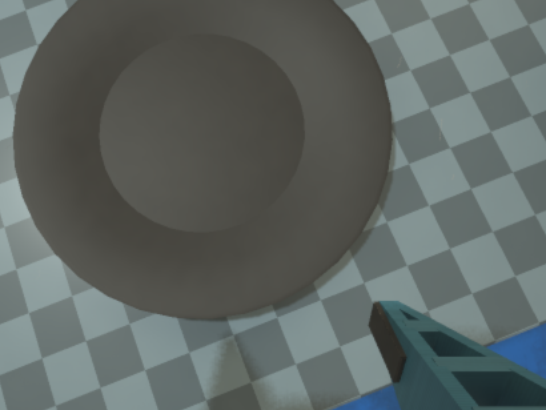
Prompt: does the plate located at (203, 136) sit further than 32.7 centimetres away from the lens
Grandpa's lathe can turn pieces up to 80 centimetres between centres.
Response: No

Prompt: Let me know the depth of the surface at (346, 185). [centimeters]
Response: About 26.8 centimetres

